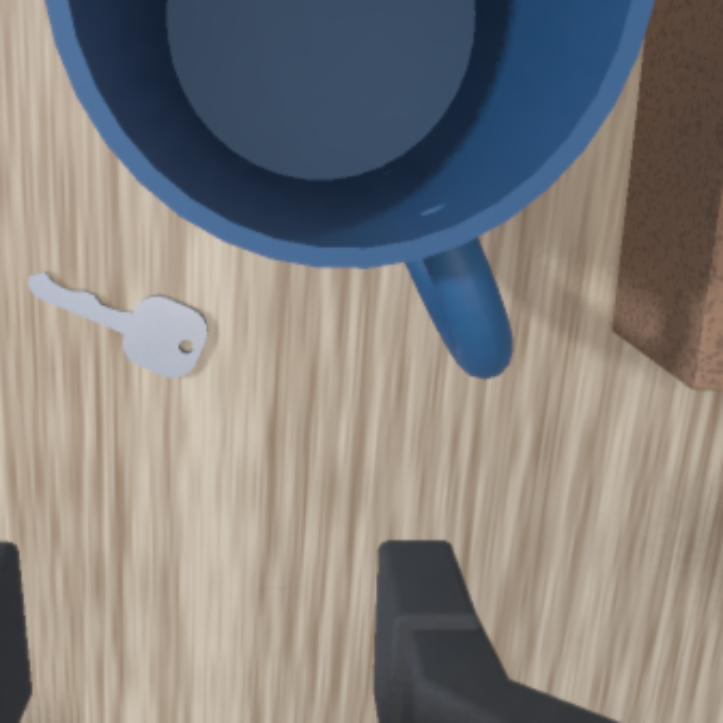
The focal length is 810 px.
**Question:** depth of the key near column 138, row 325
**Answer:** 8.4 inches

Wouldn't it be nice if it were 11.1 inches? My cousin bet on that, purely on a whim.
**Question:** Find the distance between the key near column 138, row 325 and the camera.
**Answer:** 8.4 inches

